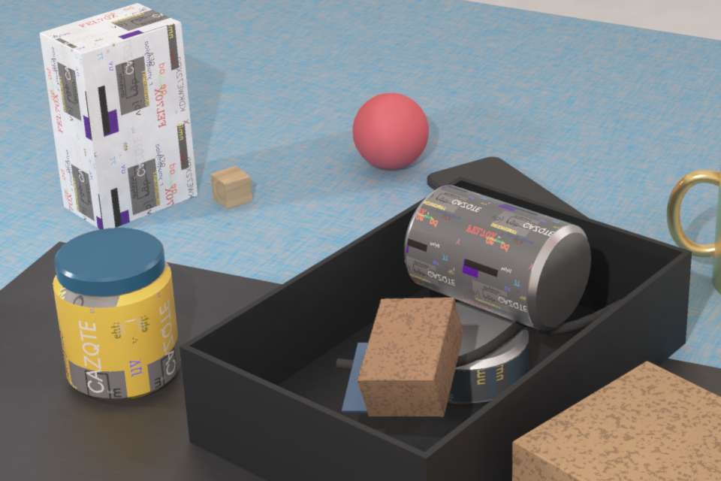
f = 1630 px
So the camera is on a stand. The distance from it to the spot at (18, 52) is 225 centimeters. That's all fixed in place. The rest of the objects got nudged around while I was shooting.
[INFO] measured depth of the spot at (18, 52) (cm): 225
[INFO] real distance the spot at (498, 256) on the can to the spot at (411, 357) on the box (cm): 15
